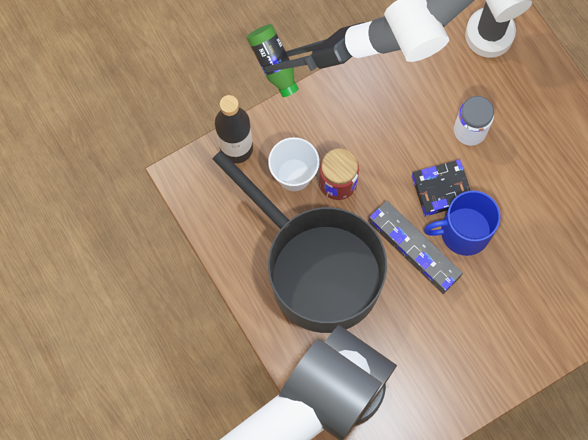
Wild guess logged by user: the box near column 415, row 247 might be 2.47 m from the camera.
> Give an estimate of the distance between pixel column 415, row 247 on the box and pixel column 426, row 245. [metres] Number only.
0.02
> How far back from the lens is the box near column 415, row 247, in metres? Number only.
2.15
